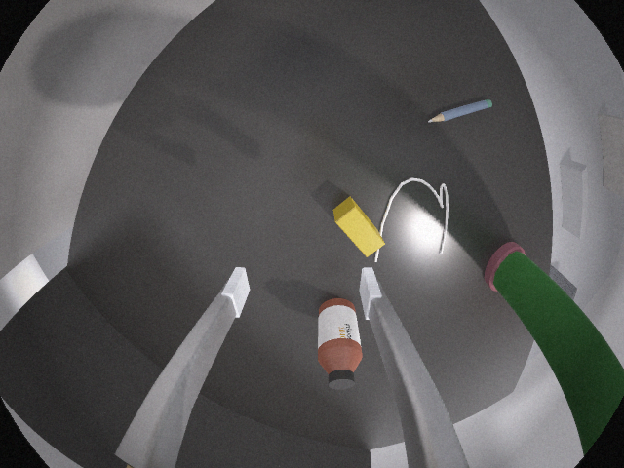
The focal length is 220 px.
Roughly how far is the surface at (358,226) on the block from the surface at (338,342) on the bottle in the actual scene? Roughly 0.137 m in a straight line.
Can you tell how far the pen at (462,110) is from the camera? It's 0.178 m away.
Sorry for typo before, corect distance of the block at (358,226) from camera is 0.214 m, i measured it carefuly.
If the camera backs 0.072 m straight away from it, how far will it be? That comes to 0.286 m.
